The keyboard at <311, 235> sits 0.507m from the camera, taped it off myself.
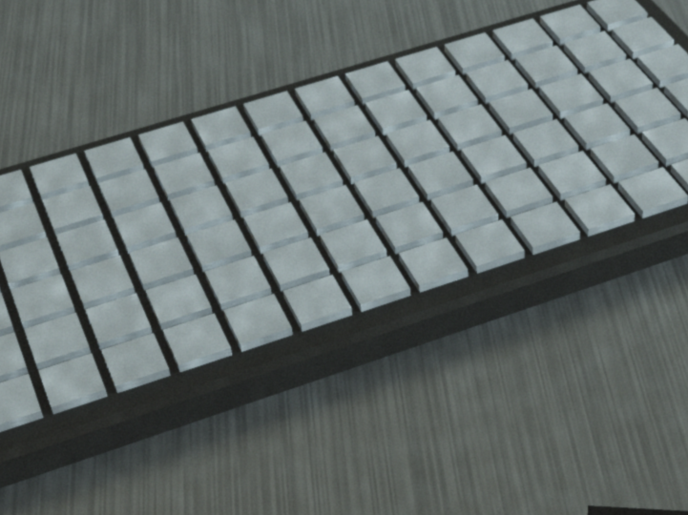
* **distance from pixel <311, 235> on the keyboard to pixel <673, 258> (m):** 0.115
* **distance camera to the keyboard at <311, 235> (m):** 0.507
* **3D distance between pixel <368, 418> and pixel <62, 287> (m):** 0.105
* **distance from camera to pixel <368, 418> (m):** 0.466
